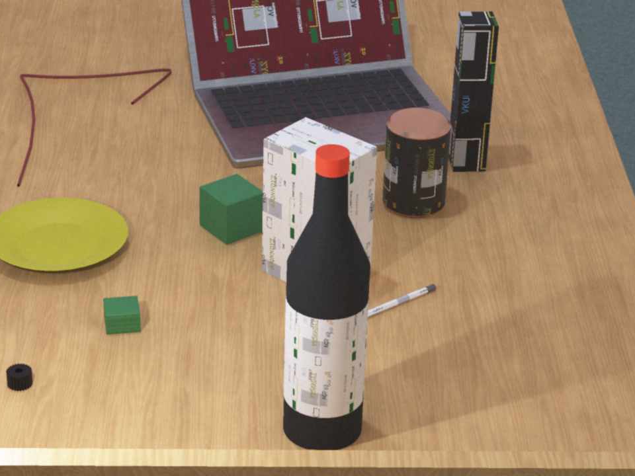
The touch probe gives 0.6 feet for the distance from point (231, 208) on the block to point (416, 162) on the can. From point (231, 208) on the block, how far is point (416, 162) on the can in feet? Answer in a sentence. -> The direct distance between point (231, 208) on the block and point (416, 162) on the can works out to 0.6 feet.
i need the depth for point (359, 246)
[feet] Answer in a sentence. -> Point (359, 246) has a depth from the camera of 4.2 feet.
